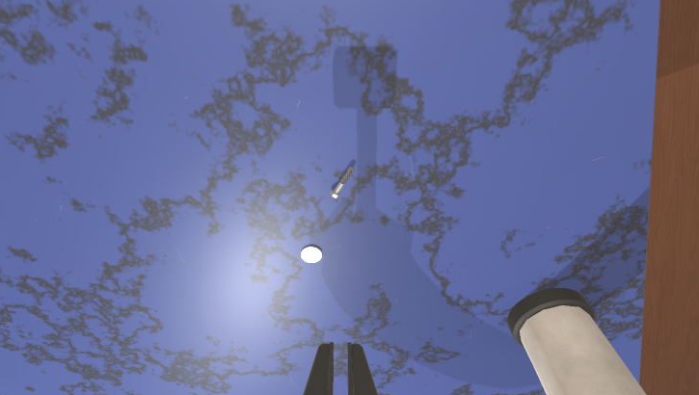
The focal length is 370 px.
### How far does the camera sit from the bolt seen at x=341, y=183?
Roughly 324 mm.

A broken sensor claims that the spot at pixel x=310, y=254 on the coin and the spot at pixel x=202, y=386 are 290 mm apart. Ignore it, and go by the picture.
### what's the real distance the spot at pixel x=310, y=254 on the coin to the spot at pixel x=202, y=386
Roughly 294 mm.

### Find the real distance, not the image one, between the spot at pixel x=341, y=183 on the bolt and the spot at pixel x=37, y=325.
Roughly 413 mm.

